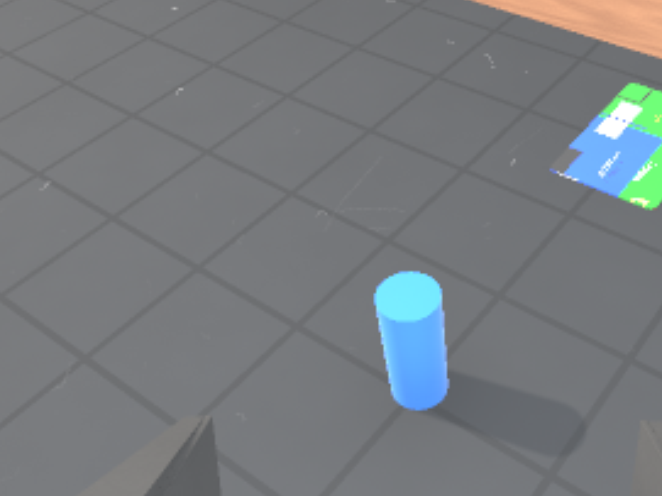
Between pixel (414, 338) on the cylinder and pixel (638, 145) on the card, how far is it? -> About 18 centimeters.
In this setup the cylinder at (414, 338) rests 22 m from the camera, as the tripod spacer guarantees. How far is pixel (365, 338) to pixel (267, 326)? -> About 4 centimeters.
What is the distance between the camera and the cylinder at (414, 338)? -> 22 m can't be right. It looks like about 22 centimeters.
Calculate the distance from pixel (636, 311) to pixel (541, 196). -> About 8 centimeters.
